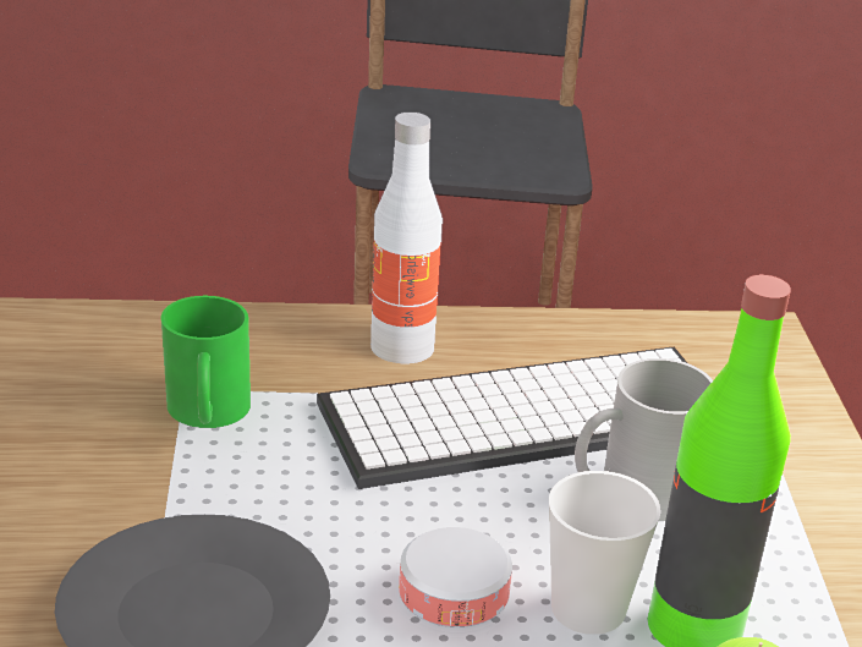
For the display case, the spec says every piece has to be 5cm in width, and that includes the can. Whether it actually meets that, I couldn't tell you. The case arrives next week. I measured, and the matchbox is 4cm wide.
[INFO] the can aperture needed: 8.2cm
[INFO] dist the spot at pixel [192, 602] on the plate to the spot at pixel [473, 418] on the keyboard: 31.8cm
